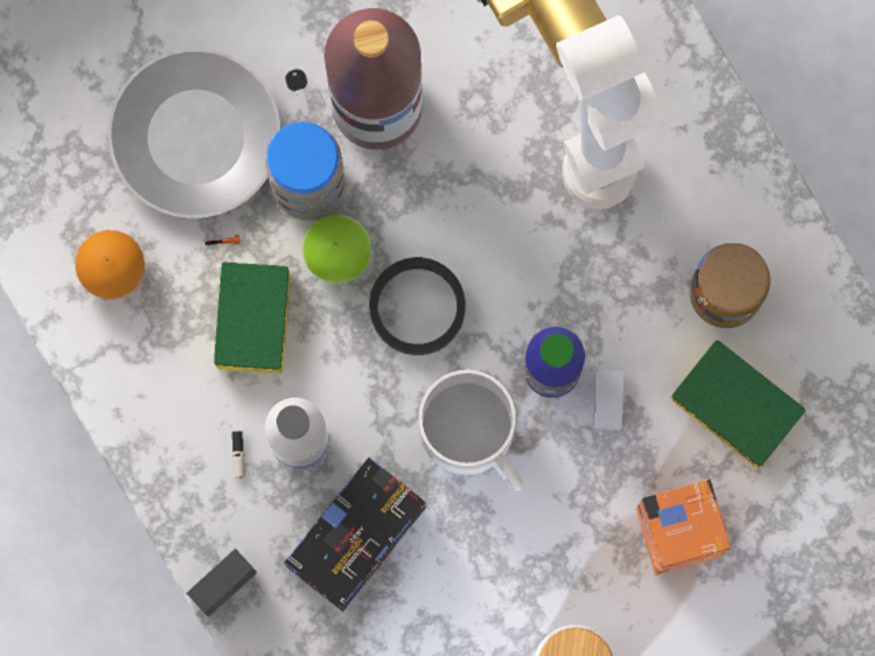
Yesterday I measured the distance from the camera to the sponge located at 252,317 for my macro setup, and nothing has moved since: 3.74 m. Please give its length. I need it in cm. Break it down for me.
Depth ≈ 374.0 cm, as given
Endpoints: (247, 371), (256, 263)
Apparent size = sqrt((256 - 247)^2 + (371 - 263)^2) = 108 px
Focal length ≈ 3580 px
True size = depth * apparent size / focal length = 374.0 * 108 / 3580 = 11.3 cm
